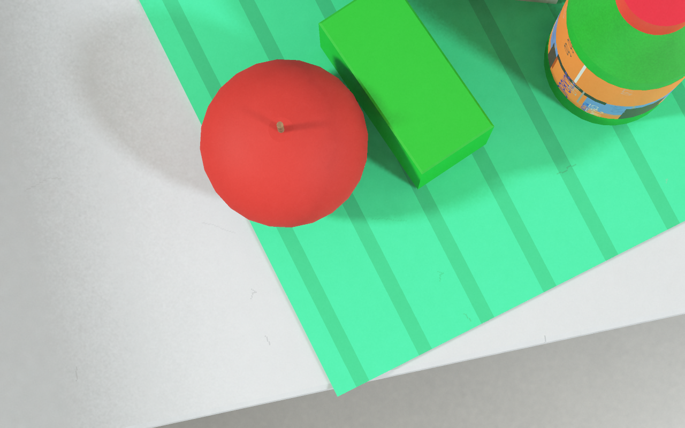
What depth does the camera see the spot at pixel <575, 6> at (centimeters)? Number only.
60
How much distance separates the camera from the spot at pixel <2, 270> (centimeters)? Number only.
68
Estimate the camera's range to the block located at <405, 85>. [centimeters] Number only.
64
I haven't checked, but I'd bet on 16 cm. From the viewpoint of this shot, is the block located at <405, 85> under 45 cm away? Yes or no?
no
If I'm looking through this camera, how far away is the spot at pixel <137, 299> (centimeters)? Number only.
68
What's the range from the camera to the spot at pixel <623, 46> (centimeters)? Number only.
59
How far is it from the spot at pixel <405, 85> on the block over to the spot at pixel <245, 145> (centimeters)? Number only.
7
